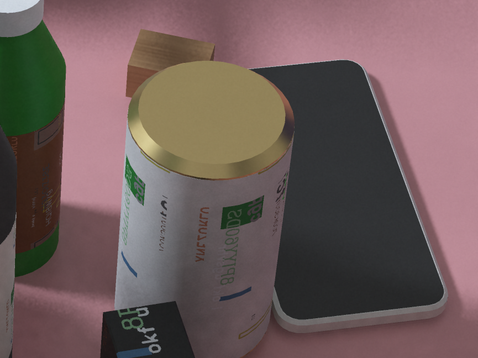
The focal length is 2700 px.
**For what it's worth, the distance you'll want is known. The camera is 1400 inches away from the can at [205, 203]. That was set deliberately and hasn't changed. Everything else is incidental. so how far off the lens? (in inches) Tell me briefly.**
I think there's been a mix-up: it looks like 41.4 inches, not 1400 inches.

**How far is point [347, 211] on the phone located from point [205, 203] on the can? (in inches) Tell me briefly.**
My estimate is 5.9 inches.

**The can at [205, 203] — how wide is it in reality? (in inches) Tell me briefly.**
2.6 inches, roughly.

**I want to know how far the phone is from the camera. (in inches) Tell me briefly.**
Looks like 46.7 inches.

